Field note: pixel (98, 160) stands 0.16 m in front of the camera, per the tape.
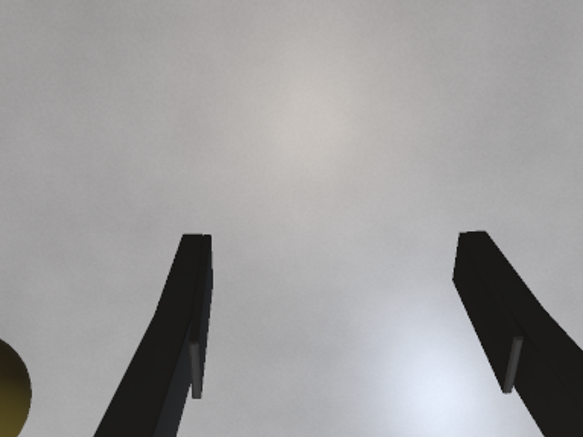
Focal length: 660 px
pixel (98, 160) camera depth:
0.16 m
